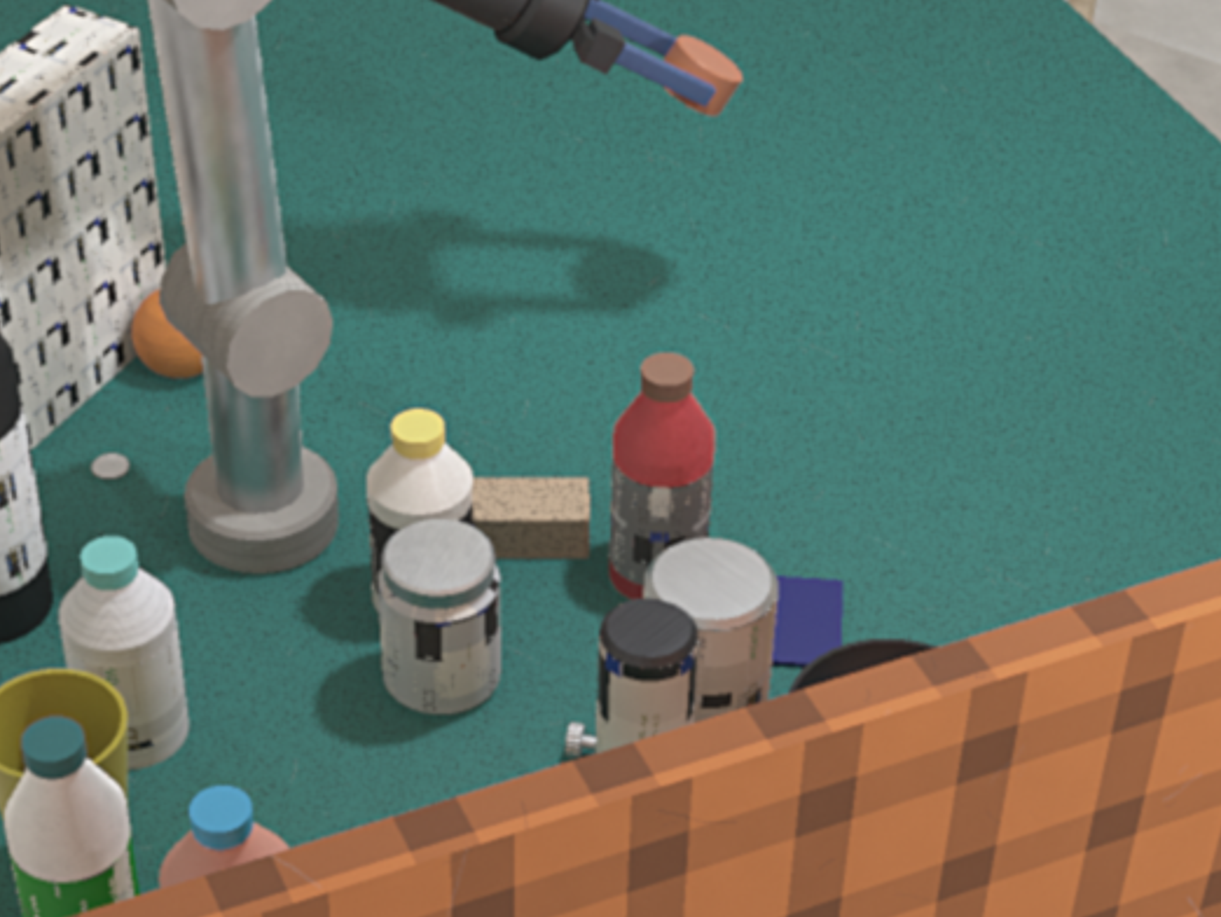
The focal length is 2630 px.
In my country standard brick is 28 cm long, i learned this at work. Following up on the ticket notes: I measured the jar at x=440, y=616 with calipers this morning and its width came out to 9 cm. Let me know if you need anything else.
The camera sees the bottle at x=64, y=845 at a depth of 175 cm.
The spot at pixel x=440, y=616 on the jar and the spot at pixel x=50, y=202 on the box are 53 cm apart.
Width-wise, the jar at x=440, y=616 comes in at 9 cm.
